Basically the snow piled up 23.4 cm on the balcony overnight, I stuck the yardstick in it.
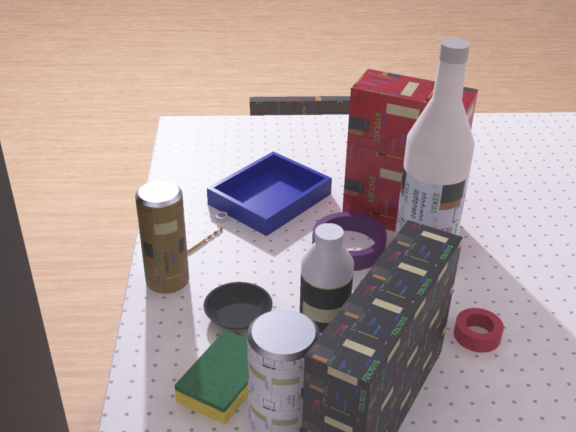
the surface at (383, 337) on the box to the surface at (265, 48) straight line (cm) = 322
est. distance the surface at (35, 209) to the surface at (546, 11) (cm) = 311.4
